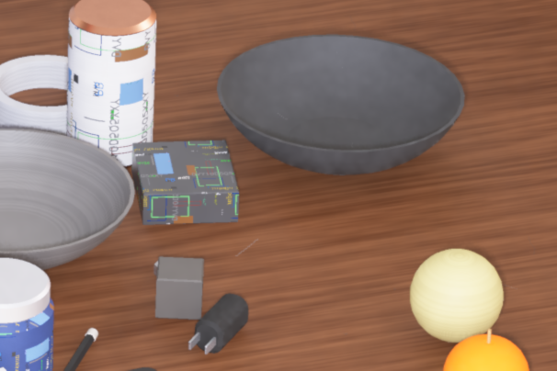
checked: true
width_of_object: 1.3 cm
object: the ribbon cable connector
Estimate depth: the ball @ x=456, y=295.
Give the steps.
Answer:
Physical size ≈ 6.6 cm
Edge pixels: (412, 310), (499, 279)
Size in the image = sqrt((499 - 412)^2 + (310 - 279)^2) = 92 px
Focal length ≈ 4420 px
Depth = focal length * physical size / size in the image = 4420 * 6.6 / 92 = 317.1 cm
